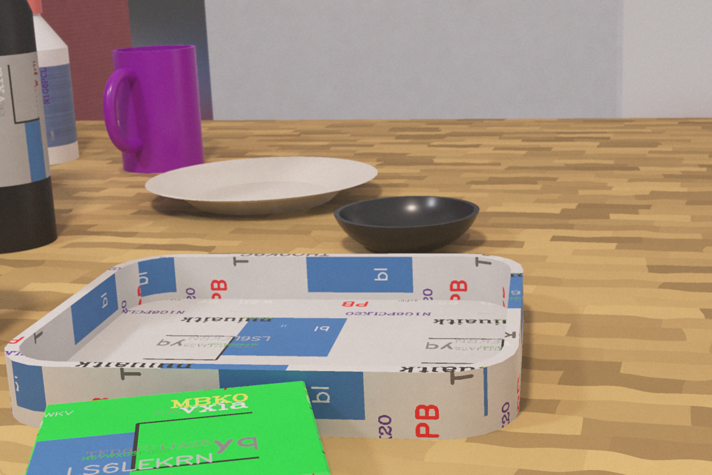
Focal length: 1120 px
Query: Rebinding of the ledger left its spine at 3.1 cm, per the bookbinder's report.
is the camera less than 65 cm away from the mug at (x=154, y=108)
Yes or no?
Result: No
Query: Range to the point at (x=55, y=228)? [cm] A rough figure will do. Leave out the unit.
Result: 69
